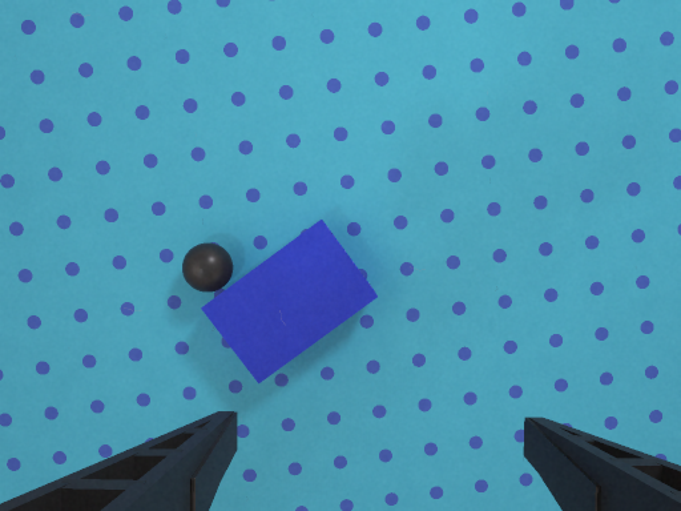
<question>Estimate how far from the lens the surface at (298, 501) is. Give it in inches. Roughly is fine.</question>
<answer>About 12 inches</answer>
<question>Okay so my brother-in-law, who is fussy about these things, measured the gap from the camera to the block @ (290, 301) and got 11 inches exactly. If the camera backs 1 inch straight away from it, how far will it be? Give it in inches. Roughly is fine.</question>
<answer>12 inches</answer>
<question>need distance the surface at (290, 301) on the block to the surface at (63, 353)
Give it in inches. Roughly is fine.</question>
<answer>About 6 inches</answer>
